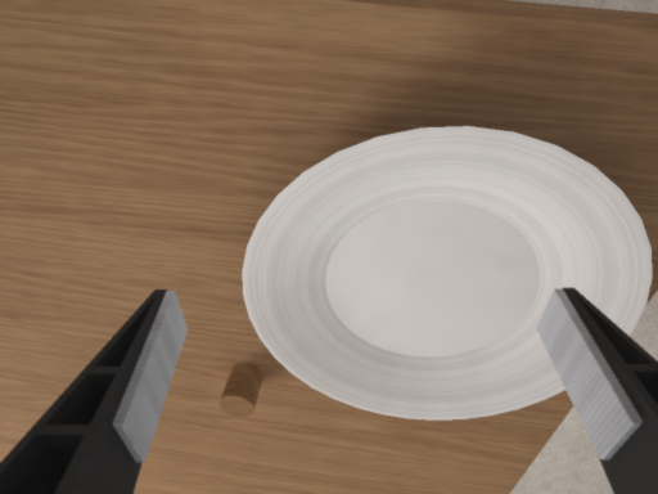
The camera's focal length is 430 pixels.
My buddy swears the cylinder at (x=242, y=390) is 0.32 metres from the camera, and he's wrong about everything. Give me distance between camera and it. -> 0.302 metres.
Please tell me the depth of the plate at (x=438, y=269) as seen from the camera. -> 0.241 metres.
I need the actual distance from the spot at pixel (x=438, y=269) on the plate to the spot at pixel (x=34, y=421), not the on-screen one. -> 0.423 metres.
